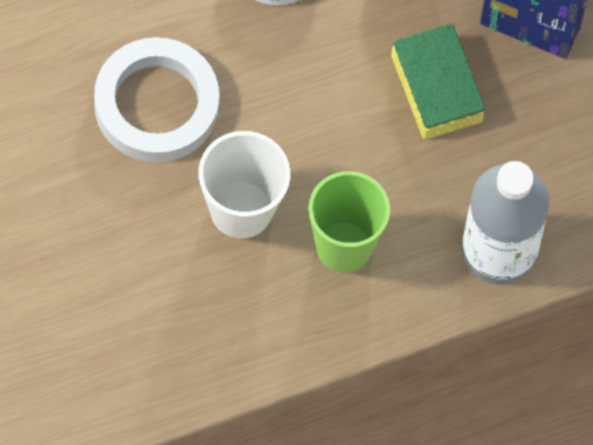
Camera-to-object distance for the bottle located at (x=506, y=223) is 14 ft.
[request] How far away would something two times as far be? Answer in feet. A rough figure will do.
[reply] That would be 28 ft.
